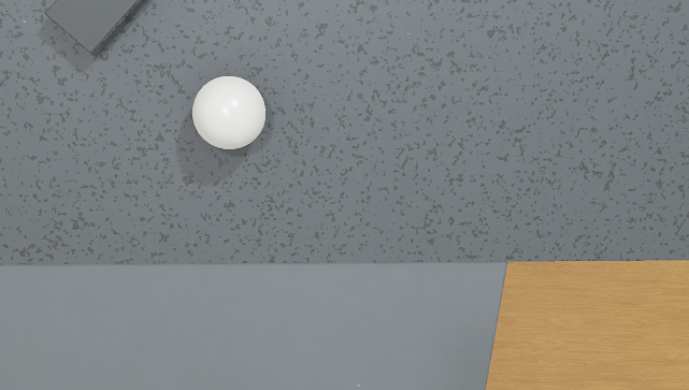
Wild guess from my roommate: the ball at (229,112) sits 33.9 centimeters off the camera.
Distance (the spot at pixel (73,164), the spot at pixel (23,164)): 2.8 centimeters.
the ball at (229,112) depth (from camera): 38.9 centimeters.
